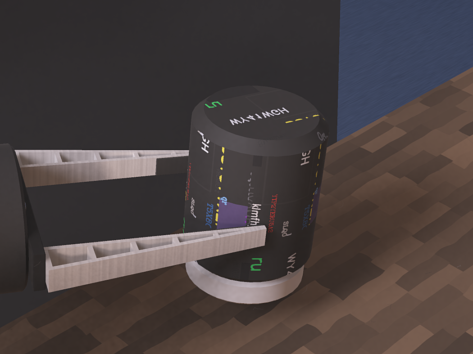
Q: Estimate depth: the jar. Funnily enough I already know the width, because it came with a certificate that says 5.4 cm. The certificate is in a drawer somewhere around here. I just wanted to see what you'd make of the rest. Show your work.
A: True span = 5.4 cm (from the question)
Opposite edges: (186, 190), (318, 200)
Apparent span = √((318 - 186)² + (200 - 190)²) = 132 px
Focal length ≈ 1090 px
Depth = focal length · true span / apparent span = 1090 · 5.4 / 132 = 44.6 cm
